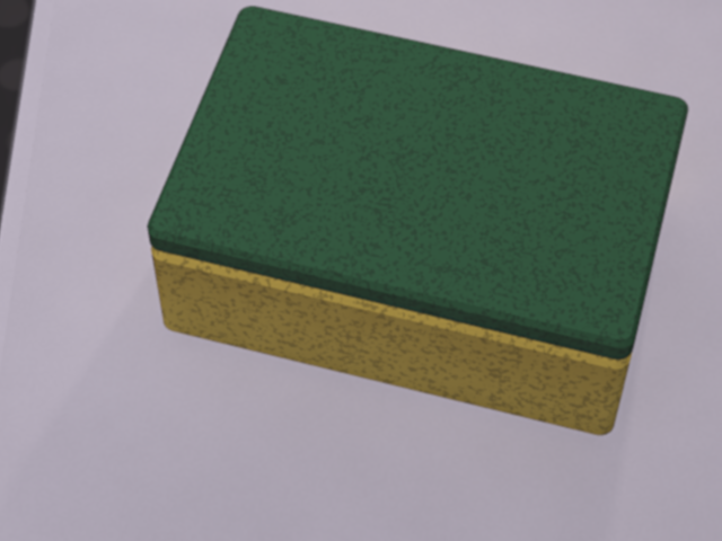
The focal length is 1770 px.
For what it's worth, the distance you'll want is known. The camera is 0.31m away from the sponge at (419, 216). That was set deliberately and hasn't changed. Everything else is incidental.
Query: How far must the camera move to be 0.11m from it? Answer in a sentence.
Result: It works out to 0.2m.
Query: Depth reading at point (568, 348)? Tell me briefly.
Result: 0.303m from the camera.
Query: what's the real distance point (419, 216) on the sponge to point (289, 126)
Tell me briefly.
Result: 0.031m
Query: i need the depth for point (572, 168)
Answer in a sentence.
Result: The camera is 0.316m from point (572, 168).
